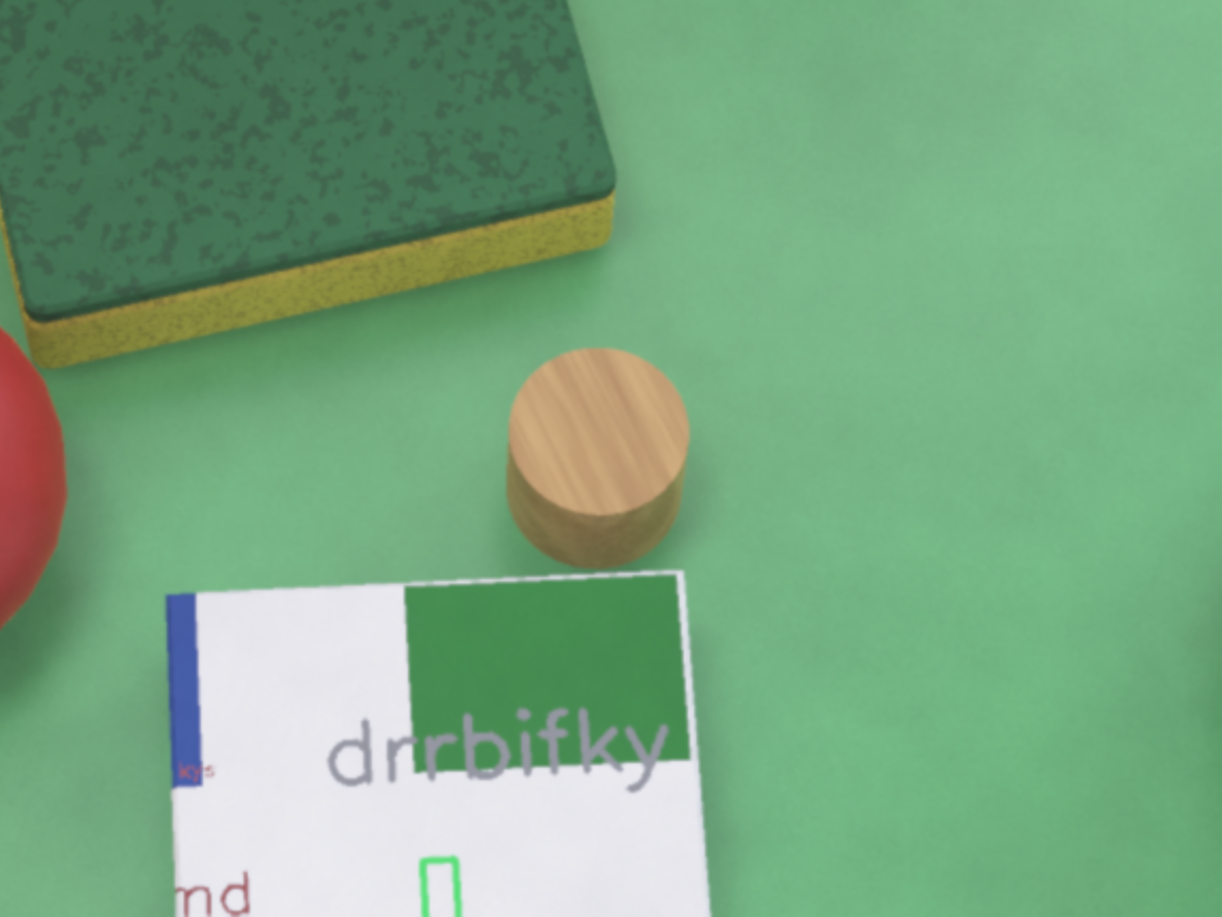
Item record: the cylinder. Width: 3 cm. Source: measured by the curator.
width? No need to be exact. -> 3 cm
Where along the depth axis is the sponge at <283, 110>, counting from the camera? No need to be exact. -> 101 cm
